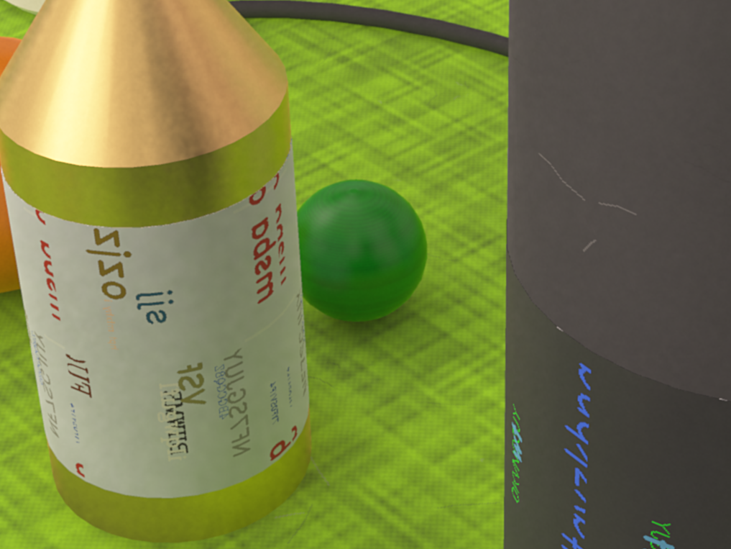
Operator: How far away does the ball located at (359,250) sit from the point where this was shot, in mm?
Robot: 535 millimetres
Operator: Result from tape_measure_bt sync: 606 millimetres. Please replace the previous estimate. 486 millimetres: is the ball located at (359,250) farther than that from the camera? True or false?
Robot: true
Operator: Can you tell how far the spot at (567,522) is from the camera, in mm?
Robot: 363 millimetres
